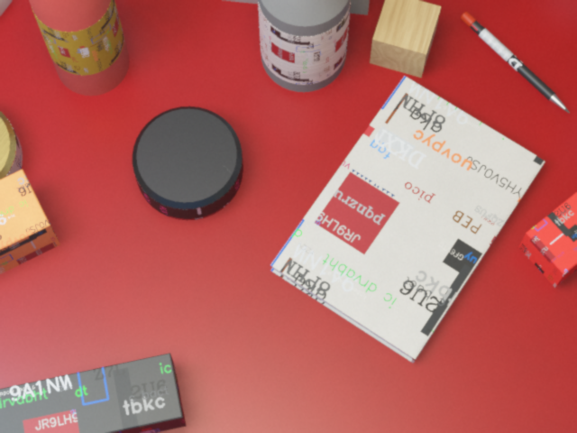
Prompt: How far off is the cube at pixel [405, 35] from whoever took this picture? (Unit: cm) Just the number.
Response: 106.5

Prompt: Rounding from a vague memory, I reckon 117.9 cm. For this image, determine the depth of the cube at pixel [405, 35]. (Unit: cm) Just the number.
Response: 106.5

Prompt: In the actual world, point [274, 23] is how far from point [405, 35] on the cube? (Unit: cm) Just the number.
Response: 12.2

